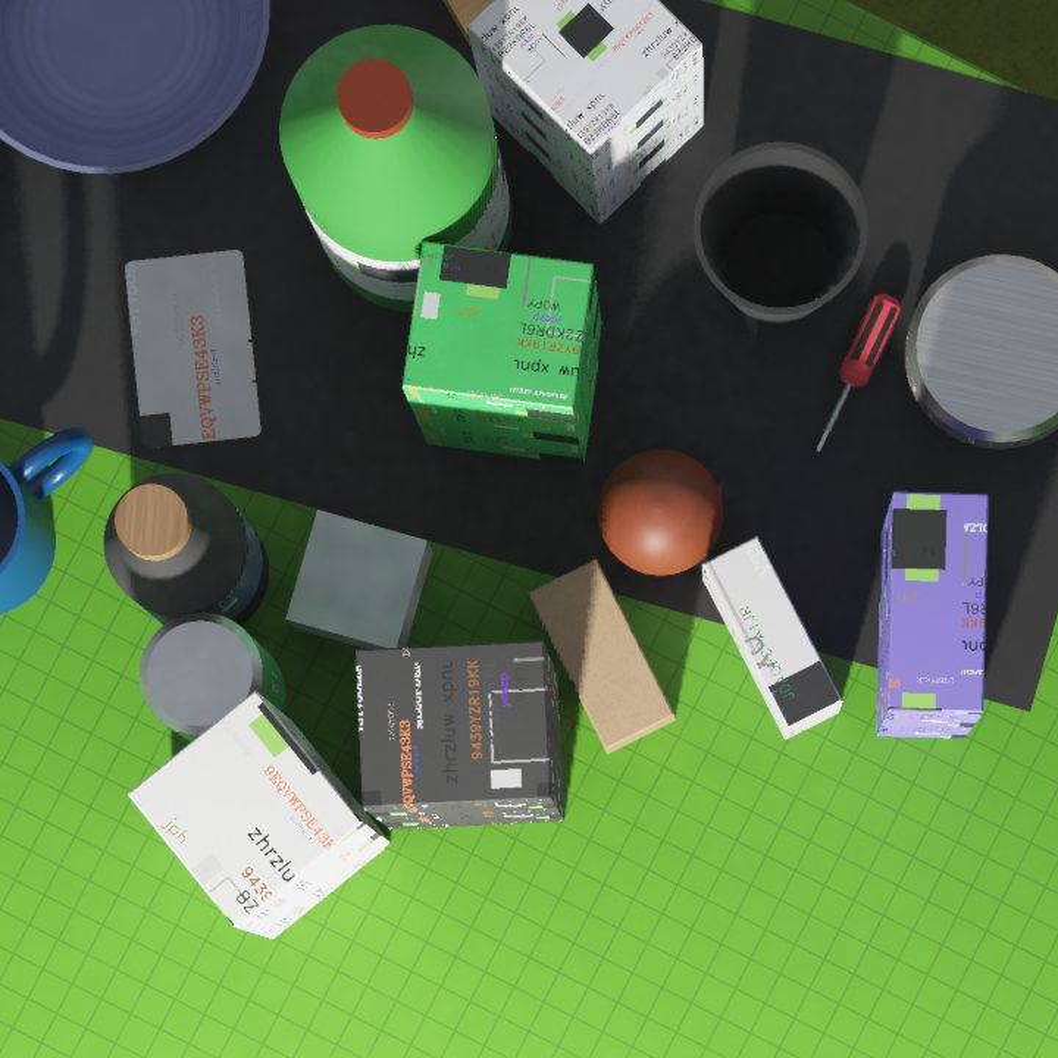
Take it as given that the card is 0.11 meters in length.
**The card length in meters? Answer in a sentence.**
The true length of the card, not its pixel size, is 0.11 meters.

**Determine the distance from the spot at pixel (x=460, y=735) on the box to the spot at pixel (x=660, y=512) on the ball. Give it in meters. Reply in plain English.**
Straight-line distance, the spot at pixel (x=460, y=735) on the box to the spot at pixel (x=660, y=512) on the ball: 0.26 meters.

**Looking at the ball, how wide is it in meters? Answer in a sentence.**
The span of the ball from edge to edge is 0.07 meters.

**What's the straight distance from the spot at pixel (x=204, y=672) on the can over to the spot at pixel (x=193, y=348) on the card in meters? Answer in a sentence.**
As the crow flies, the spot at pixel (x=204, y=672) on the can to the spot at pixel (x=193, y=348) on the card is 0.27 meters.

